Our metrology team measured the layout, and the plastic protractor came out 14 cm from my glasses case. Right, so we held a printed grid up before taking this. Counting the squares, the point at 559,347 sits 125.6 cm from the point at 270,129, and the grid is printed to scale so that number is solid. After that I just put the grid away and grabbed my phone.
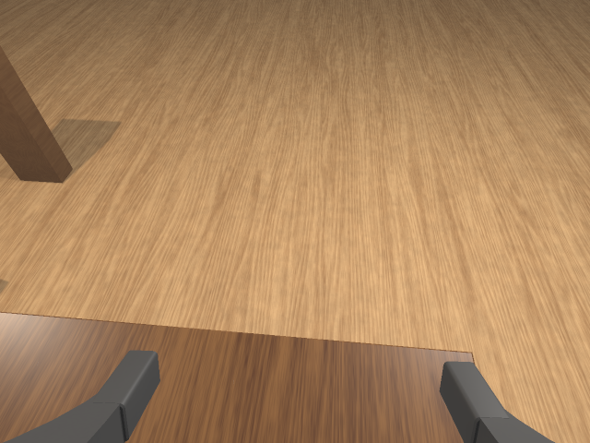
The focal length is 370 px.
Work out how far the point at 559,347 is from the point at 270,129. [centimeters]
125.6 cm.
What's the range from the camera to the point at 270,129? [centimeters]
161.1 cm.
